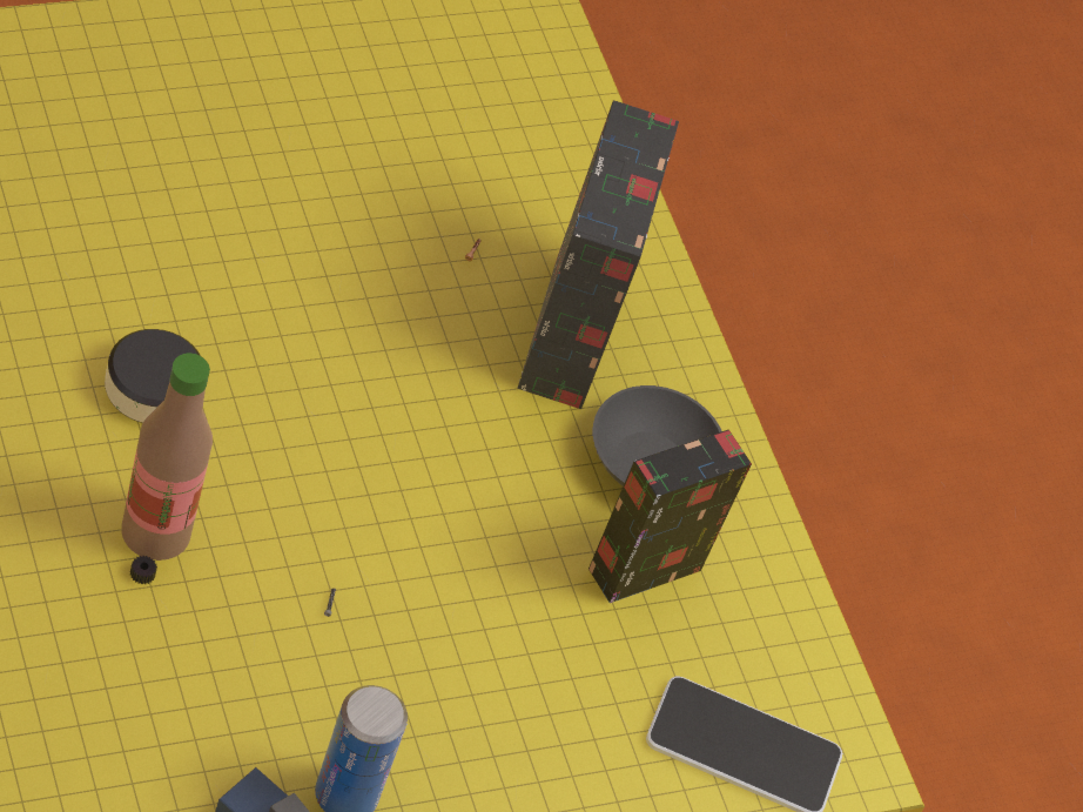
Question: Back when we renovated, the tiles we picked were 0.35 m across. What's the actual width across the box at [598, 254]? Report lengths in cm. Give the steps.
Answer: Depth ≈ 263.0 cm
Opposite edges: (563, 242), (636, 268)
Size in the image = sqrt((636 - 563)^2 + (268 - 242)^2) = 77 px
Focal length ≈ 3090 px
Actual size = depth * size in the image / focal length = 263.0 * 77 / 3090 = 6.6 cm
